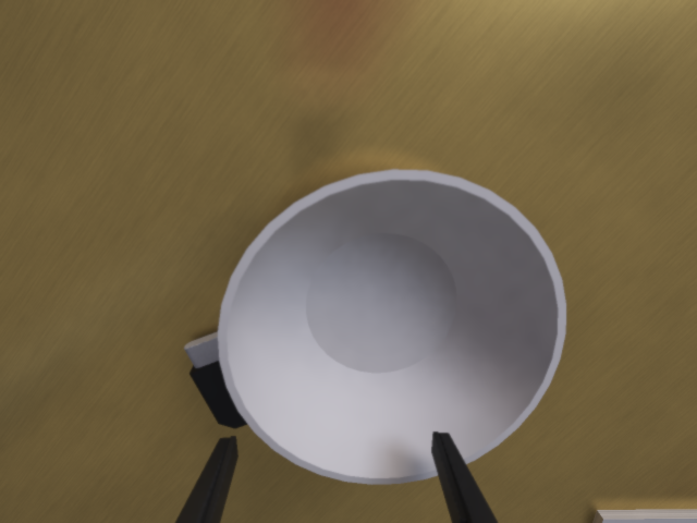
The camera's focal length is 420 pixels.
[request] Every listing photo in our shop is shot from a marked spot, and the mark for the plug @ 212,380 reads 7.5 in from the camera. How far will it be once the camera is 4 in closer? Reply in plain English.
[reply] Going by the figure you gave, it's 3.5 in.
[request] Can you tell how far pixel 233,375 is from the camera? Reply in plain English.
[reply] The z-distance from the camera to pixel 233,375 is 6.2 in.
